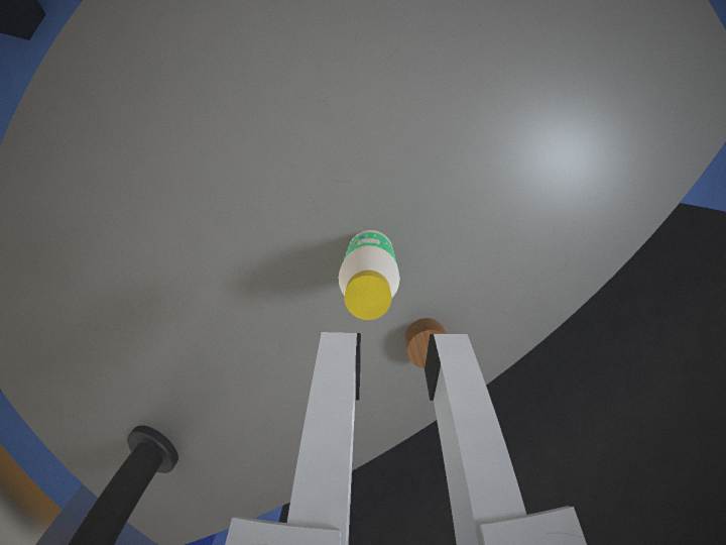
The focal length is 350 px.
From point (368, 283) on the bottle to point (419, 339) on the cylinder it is 14.9 cm.
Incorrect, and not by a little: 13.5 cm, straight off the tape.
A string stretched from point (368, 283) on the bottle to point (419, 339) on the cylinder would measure 13.5 cm.
